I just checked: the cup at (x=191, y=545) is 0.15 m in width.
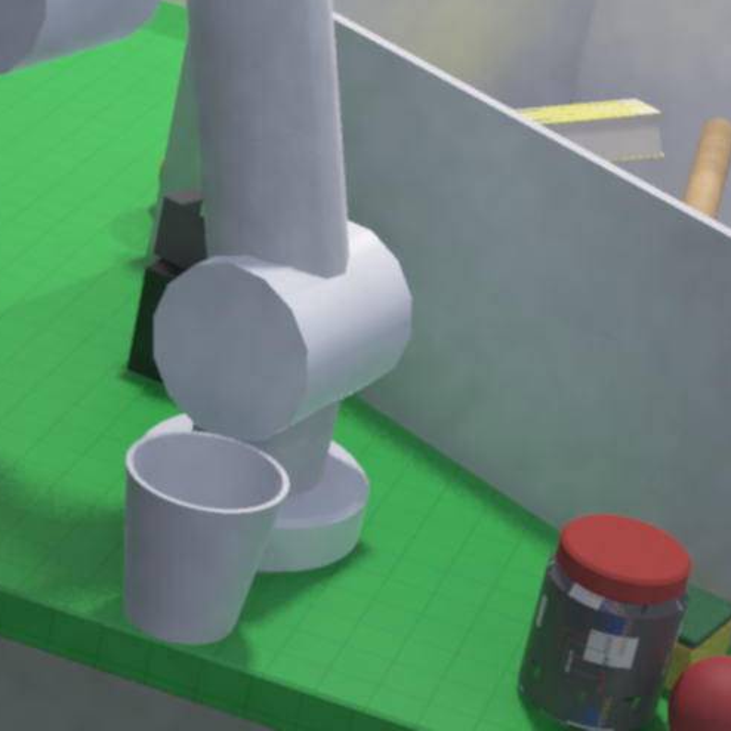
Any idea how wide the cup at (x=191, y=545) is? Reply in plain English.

You said it's 0.15 m.

